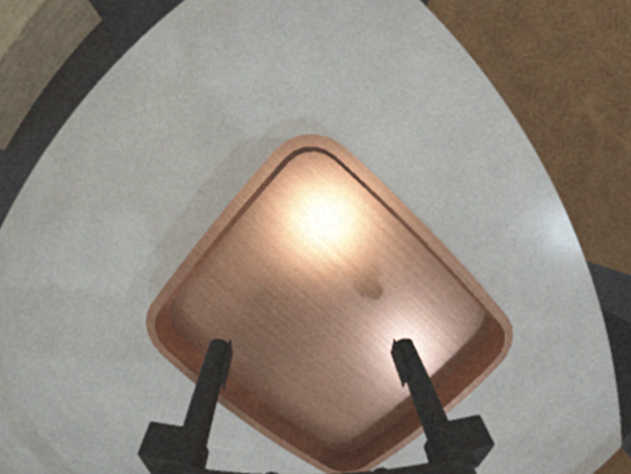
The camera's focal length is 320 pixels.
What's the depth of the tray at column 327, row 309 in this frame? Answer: Looks like 20.6 cm.
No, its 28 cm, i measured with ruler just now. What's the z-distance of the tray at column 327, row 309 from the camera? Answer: It's 28 cm away.
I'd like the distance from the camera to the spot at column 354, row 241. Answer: It's 27.1 cm away.
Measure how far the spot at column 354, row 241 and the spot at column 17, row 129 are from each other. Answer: It comes to 257.2 cm.
